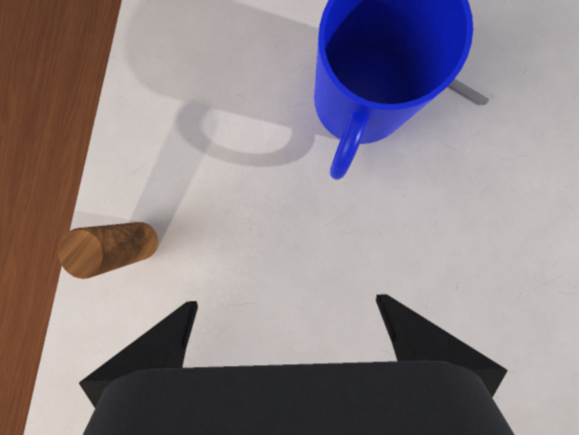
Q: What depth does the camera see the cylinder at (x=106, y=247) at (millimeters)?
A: 191 millimeters
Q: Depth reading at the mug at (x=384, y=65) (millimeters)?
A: 242 millimeters
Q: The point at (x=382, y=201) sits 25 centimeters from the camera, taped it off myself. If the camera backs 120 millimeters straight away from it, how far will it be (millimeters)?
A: 370 millimeters
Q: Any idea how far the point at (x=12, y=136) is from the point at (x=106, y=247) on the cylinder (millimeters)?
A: 1428 millimeters
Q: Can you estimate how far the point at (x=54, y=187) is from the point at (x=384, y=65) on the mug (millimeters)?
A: 1362 millimeters
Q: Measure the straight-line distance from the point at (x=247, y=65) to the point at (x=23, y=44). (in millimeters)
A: 1456 millimeters
